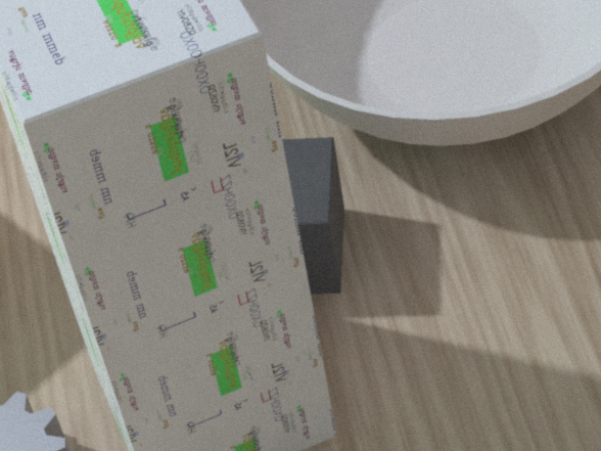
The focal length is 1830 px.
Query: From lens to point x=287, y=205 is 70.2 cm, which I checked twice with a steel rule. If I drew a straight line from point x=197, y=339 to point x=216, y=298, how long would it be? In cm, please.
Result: 2.3
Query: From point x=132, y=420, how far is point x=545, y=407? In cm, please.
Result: 19.1
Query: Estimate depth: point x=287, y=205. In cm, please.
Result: 70.2
